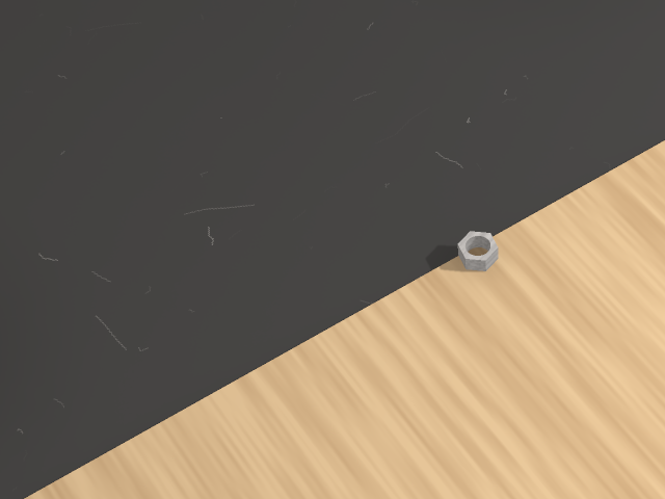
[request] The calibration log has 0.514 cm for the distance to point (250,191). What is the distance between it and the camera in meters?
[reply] Roughly 0.514 metres. The 0.514 cm figure must have the wrong number or unit.
